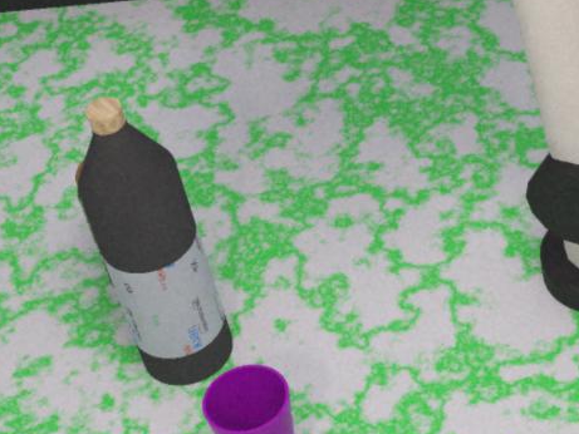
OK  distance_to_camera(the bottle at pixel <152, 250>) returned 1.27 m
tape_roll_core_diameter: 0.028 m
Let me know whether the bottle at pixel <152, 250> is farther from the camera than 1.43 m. no
